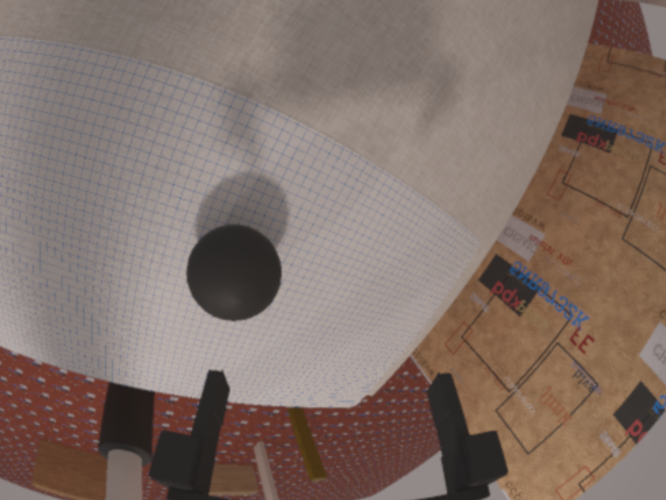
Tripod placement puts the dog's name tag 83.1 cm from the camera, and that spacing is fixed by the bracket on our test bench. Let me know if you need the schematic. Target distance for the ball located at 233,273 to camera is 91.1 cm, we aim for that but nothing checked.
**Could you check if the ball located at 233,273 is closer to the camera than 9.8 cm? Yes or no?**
No.

